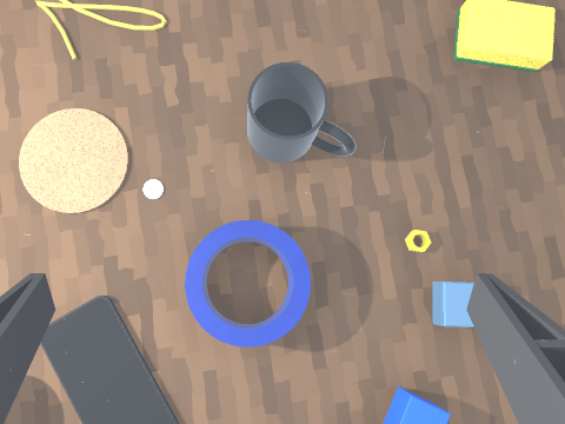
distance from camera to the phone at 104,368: 426 millimeters
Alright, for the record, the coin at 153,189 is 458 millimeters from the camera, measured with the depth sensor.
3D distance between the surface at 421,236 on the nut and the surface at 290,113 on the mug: 172 millimeters
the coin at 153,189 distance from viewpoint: 458 millimeters
